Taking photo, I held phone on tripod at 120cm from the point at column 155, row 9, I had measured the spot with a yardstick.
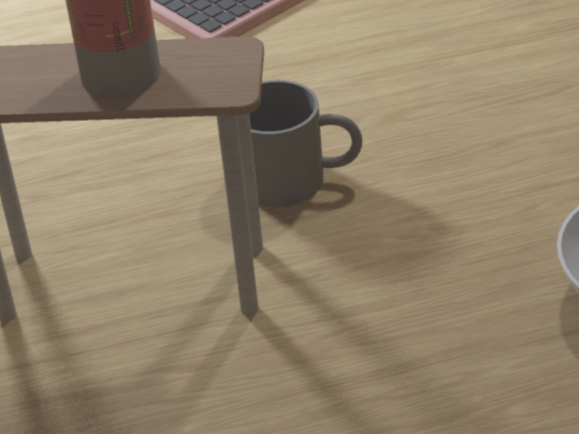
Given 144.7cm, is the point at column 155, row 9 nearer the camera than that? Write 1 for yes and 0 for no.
1
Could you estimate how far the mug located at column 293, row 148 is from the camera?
98.5cm
